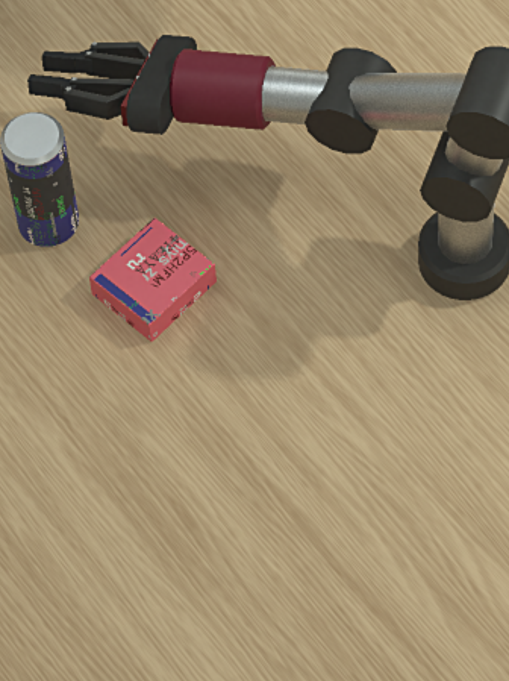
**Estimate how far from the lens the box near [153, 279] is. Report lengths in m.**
2.35 metres

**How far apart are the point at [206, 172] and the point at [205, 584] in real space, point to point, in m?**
0.39 metres

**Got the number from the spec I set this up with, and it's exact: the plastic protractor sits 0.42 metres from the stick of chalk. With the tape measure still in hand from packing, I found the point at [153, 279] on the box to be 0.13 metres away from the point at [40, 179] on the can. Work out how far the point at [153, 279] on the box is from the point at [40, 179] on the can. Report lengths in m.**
0.13 metres

